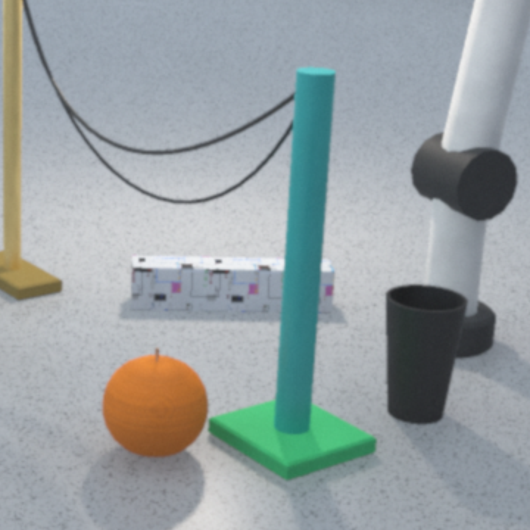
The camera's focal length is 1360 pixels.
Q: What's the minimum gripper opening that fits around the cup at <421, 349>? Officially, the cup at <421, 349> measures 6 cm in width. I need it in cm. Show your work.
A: True span = 6.0 cm, as given
There's nothing to calculate: the width is 6.0 cm.
